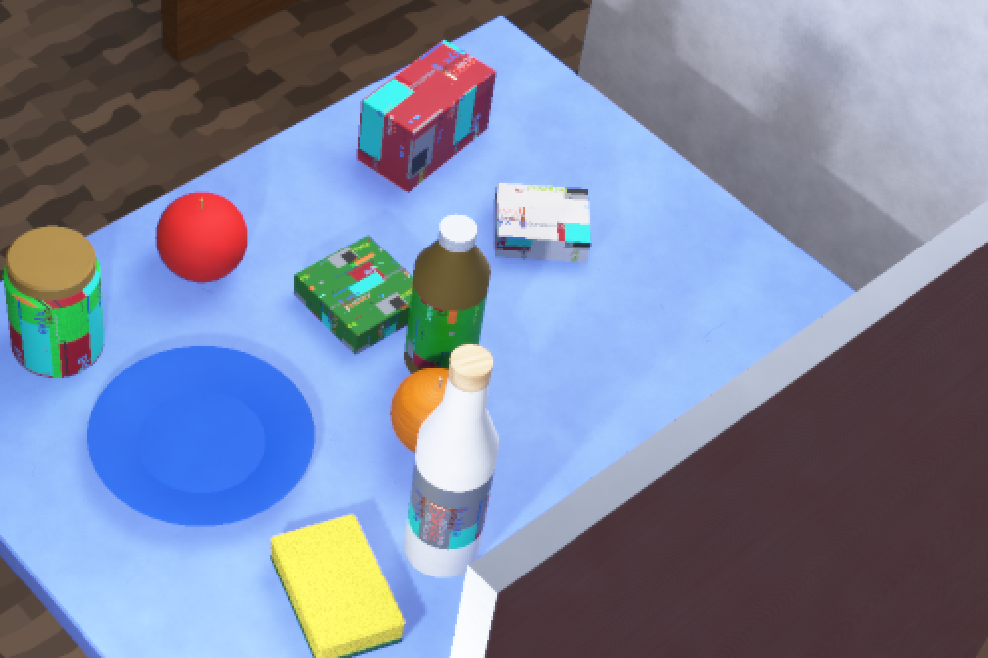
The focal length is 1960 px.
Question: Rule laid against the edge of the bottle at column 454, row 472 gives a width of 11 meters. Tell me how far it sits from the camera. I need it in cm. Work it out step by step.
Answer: 11 meters can't be right, so I'll go by the picture.
True size ~ 5.8 cm
Edge pixels: (415, 455), (494, 466)
Size in pixels = sqrt((494 - 415)**2 + (466 - 455)**2) = 80 px
Distance from the camera = focal length * true size / size in pixels = 1960 * 5.8 / 80 = 142.1 cm
